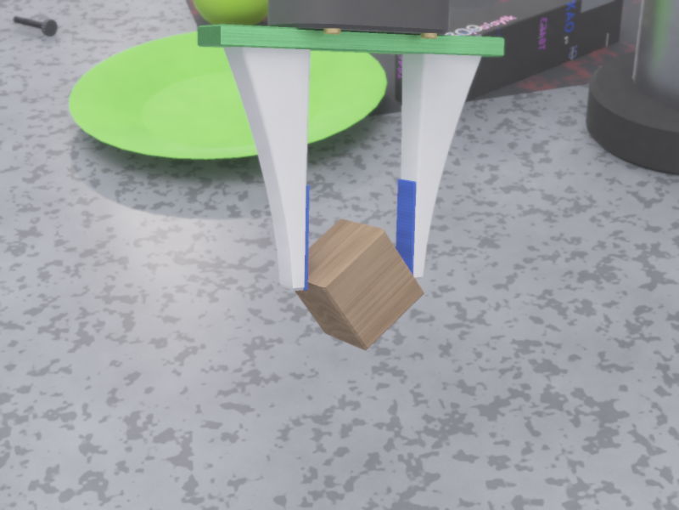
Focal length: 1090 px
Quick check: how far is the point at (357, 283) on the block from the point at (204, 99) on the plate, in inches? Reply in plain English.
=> About 19 inches apart.
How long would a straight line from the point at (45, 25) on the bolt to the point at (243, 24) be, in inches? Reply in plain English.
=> Around 6 inches, point to point.
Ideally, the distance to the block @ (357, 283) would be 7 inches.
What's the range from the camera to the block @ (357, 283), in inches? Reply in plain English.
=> I'd estimate 13 inches.
